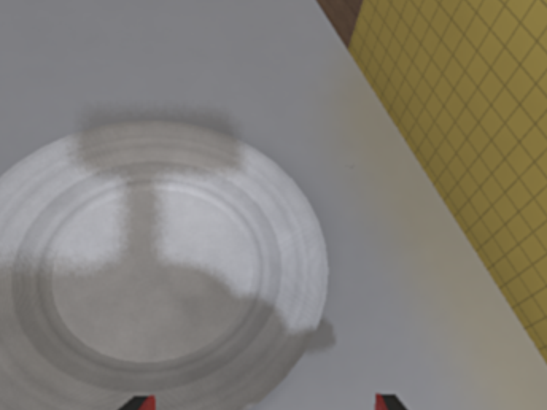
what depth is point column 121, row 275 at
21.8cm.
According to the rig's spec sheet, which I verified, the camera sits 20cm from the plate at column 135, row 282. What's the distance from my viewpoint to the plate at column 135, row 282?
The stated value is 20cm.
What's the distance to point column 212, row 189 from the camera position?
Depth: 22.9cm.
